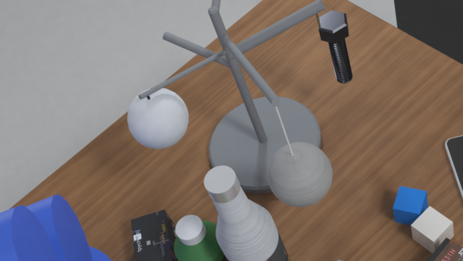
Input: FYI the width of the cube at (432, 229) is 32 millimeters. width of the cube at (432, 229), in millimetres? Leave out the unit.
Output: 32
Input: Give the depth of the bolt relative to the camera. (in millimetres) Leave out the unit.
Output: 747
